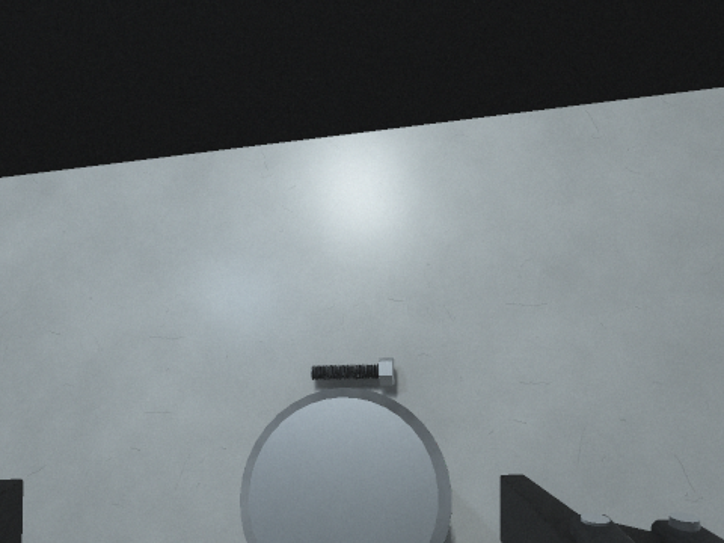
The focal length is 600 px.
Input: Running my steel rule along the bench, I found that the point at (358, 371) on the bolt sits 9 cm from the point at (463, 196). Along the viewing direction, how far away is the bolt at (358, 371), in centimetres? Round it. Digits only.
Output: 23
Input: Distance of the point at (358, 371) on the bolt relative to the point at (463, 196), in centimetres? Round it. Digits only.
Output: 9
